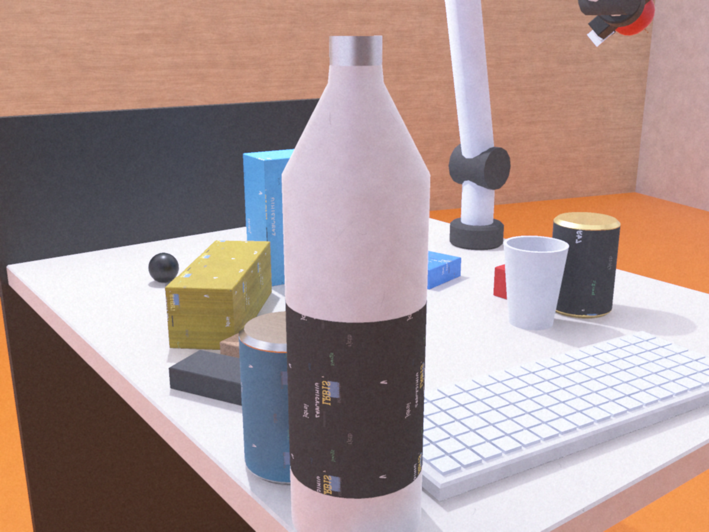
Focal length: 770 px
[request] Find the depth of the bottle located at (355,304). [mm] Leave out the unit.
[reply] 435
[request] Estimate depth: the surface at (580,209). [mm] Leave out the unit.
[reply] 4212
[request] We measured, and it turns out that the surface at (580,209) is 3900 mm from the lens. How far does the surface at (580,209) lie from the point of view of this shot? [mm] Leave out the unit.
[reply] 3900
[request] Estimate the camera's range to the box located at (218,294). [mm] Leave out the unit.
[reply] 719
